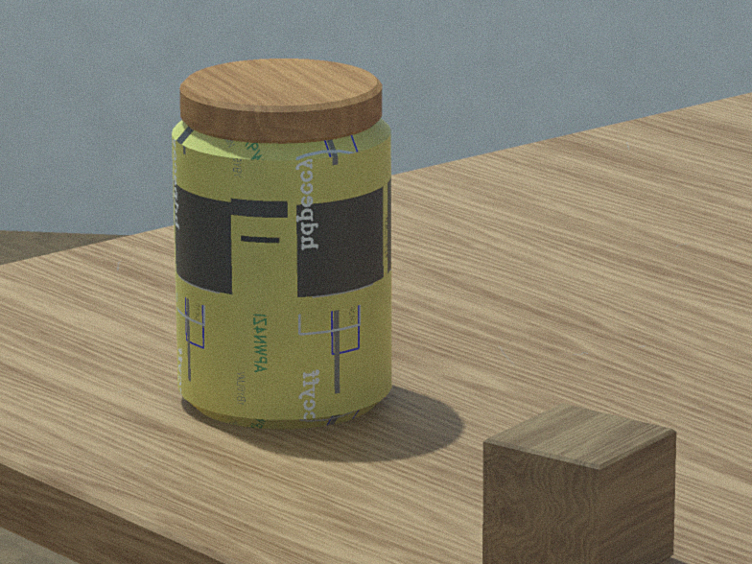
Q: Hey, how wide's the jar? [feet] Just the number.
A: 0.3
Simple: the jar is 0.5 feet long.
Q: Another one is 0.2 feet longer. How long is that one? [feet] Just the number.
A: 0.7
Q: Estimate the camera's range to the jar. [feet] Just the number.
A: 4.9
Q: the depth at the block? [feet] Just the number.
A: 4.5
